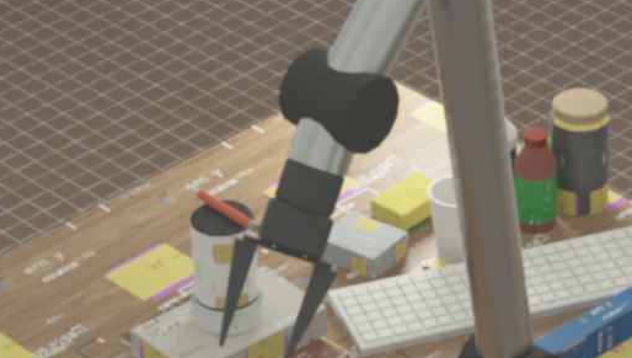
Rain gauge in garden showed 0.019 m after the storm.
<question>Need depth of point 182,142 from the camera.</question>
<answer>I'd say 5.31 m.</answer>
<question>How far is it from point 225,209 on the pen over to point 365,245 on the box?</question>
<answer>Just about 0.33 m.</answer>
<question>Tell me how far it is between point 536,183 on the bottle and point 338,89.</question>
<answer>The distance is about 0.83 m.</answer>
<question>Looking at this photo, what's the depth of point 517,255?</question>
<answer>Looks like 3.31 m.</answer>
